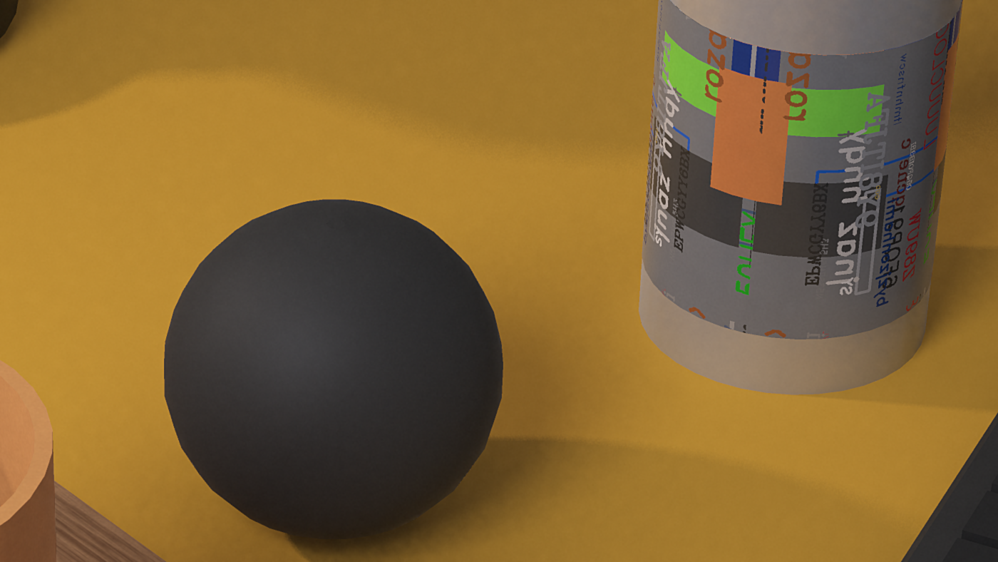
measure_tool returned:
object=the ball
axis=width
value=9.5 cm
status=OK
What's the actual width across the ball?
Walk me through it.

Actual span = 9.5 cm (as stated)
Answer: 9.5 cm
